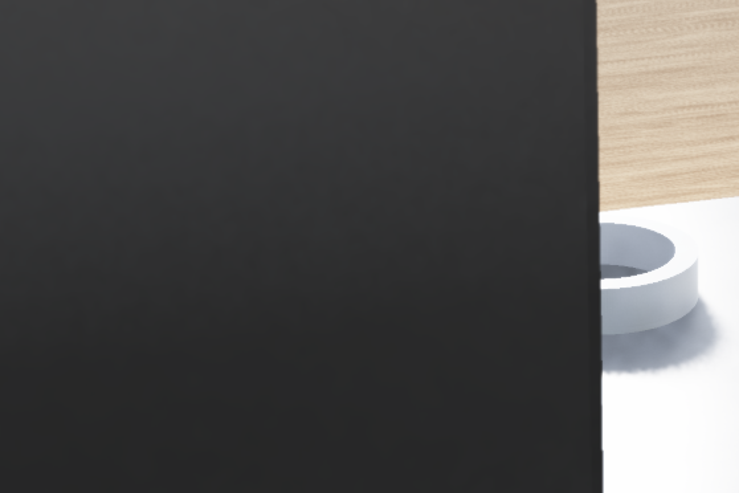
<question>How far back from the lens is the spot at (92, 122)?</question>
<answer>The distance between the lens and the spot at (92, 122) is 217 millimetres.</answer>
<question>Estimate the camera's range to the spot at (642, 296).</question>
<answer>The distance between the lens and the spot at (642, 296) is 698 millimetres.</answer>
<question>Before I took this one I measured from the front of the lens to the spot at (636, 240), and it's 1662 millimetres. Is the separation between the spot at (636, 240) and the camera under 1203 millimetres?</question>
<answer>No.</answer>
